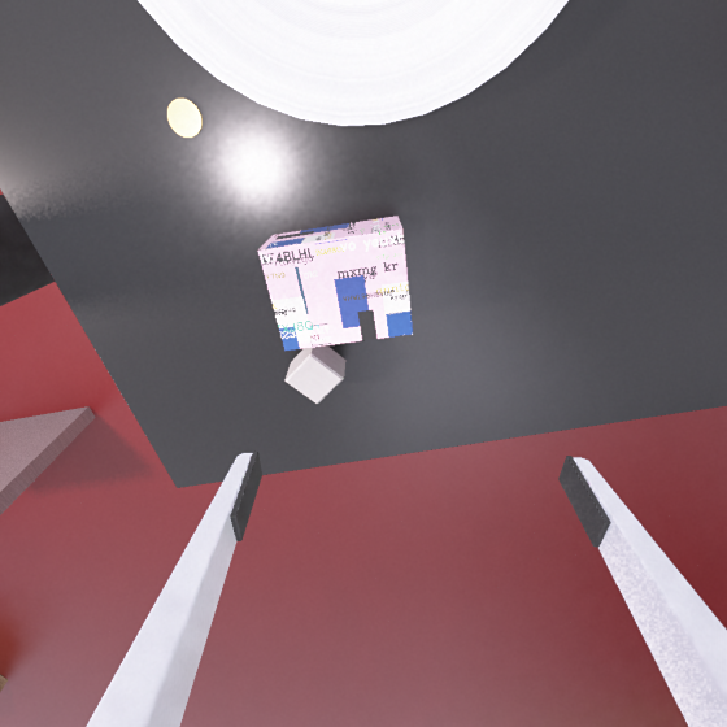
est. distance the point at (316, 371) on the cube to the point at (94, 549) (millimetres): 1975
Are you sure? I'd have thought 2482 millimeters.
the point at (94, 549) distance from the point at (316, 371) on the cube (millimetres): 1975
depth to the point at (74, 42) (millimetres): 218
